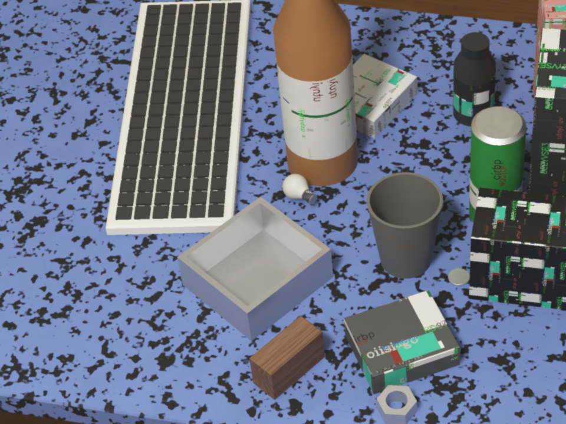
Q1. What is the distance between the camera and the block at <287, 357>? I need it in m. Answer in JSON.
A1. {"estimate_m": 1.34}

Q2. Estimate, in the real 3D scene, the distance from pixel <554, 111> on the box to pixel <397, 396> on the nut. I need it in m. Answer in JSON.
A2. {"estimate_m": 0.31}

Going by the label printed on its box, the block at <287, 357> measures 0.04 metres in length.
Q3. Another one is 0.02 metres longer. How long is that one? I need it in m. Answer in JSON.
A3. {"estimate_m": 0.06}

